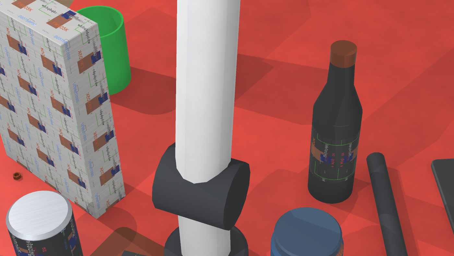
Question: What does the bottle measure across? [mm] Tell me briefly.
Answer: Just about 58 millimetres.

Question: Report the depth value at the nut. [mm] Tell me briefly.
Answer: Estimated at 1071 millimetres.

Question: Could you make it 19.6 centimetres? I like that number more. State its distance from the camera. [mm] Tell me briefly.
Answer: About 1071 millimetres from the camera.

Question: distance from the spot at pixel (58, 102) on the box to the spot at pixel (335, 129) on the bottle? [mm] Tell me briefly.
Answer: Somewhere around 327 millimetres.

